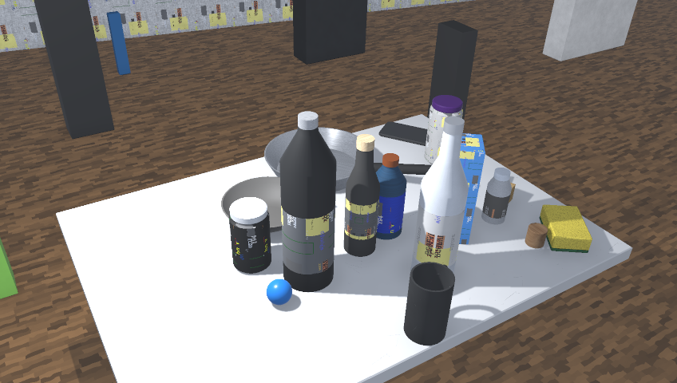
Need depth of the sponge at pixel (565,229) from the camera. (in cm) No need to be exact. About 112 centimetres
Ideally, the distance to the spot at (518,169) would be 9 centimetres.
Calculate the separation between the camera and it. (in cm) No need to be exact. About 257 centimetres
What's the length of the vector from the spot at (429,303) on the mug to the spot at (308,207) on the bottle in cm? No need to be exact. About 23 centimetres
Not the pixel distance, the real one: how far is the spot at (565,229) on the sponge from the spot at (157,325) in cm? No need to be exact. About 75 centimetres
